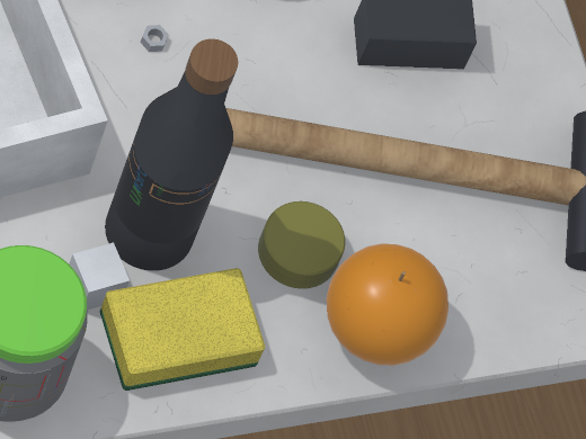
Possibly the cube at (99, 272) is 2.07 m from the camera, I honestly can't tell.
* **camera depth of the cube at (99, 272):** 2.59 m
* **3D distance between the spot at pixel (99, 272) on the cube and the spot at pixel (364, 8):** 0.28 m
